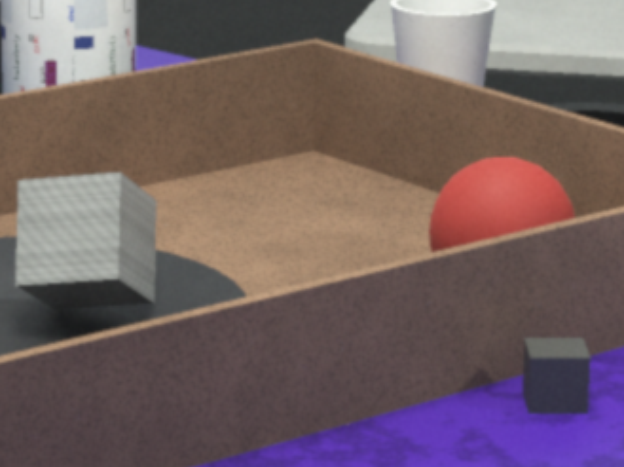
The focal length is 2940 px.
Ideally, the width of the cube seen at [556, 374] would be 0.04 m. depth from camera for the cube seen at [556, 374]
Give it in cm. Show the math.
Real span: about 3.2 cm
Endpoints: (524, 375), (588, 375)
Apparent span = 588 - 524 = 64 px
Distance from the camera = focal length * real span / apparent span = 2940 * 3.2 / 64 = 147.0 cm
